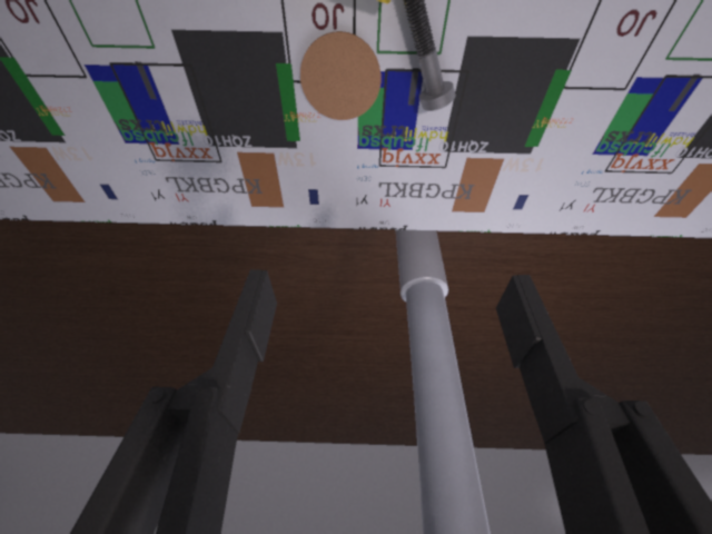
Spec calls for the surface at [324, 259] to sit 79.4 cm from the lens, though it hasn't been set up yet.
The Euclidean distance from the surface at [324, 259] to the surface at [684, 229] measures 134.8 cm.
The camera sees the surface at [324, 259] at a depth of 170 cm.
